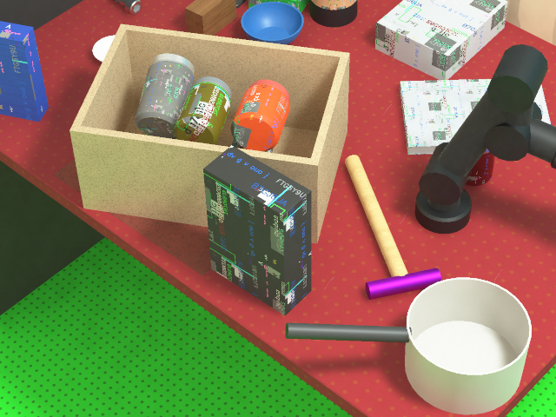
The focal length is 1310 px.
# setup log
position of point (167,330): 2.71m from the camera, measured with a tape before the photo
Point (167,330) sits 2.71m from the camera.
